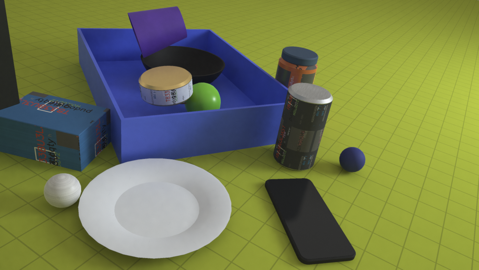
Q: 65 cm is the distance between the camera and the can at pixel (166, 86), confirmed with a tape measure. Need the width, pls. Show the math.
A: Distance from the camera ≈ 65.0 cm (from the question)
Edges: (140, 88), (192, 83)
Size in the image = sqrt((192 - 140)^2 + (88 - 83)^2) = 52 px
Focal length ≈ 390 px
Actual size = distance from the camera * size in the image / focal length = 65.0 * 52 / 390 = 8.7 cm
